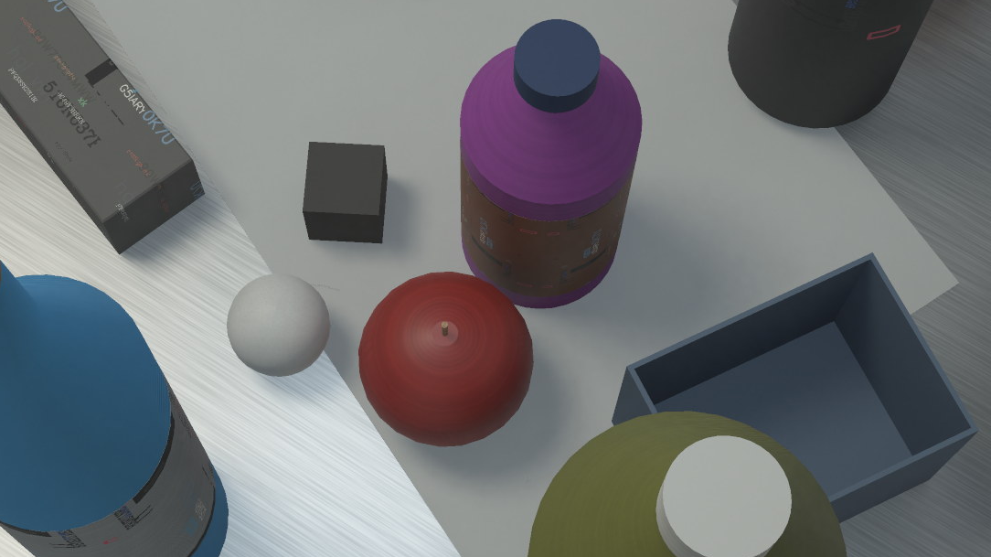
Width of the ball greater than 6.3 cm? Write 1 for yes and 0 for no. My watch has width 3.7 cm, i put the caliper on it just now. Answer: 0
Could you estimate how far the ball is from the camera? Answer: The camera is 71.3 cm from the ball.
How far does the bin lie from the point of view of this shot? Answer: 74.2 cm from the camera.
